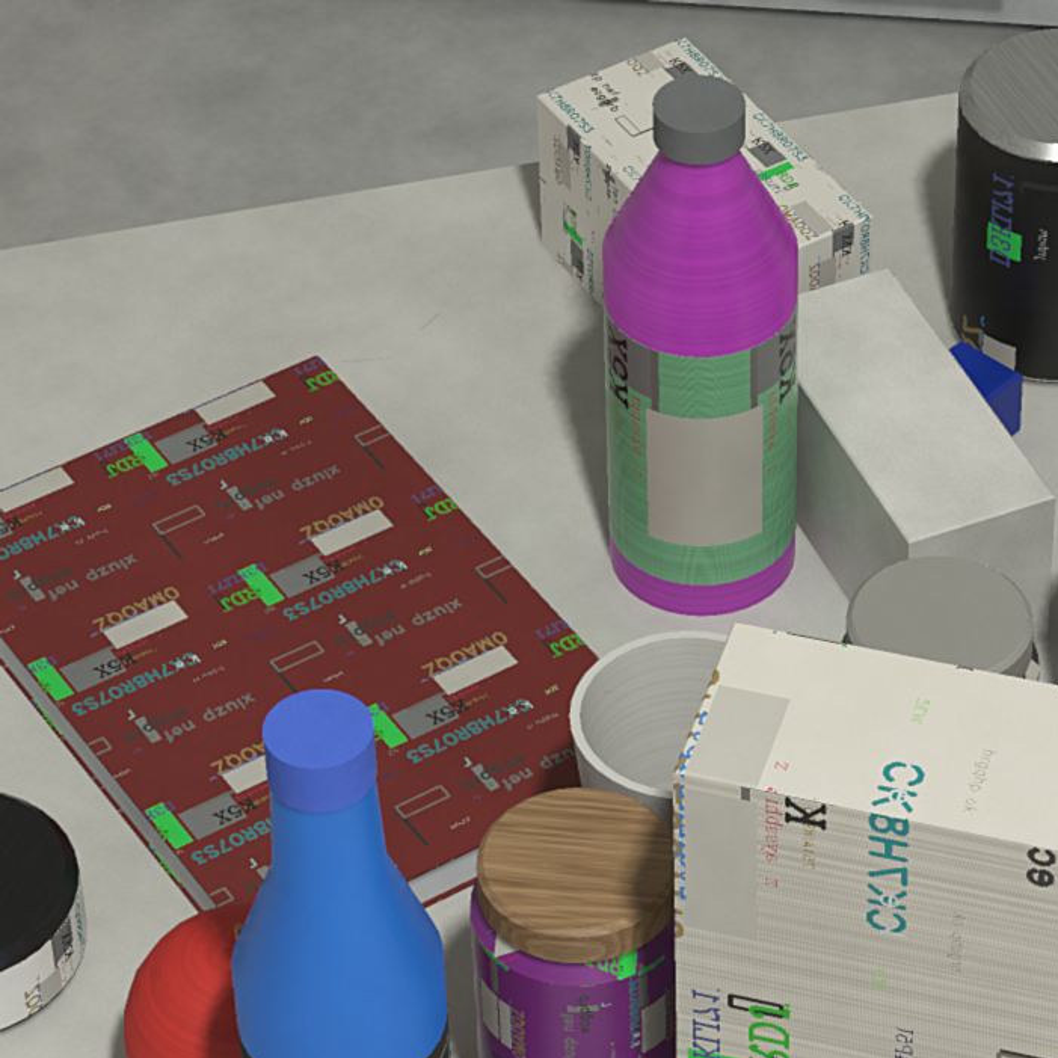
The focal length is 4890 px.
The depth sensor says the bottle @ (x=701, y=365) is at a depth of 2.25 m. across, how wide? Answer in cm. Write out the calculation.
Depth ≈ 225.0 cm (your figure)
Opposite edges: (604, 345), (797, 345)
Size in the image = 797 - 604 = 193 px
Physical size = depth × size in the image / focal length = 225.0 × 193 / 4890 = 8.9 cm
